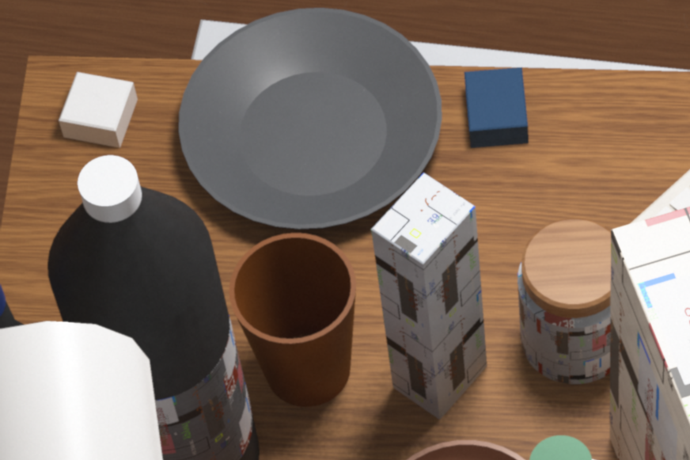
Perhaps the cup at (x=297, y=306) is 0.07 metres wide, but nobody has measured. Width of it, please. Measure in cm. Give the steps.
Depth ≈ 162.8 cm
Endpoints: (249, 343), (355, 292)
Size in the image = √((355 − 249)² + (343 − 292)²) = 118 px
Focal length ≈ 2790 px
Actual size = depth × size in the image ÷ focal length = 162.8 × 118 ÷ 2790 = 6.9 cm
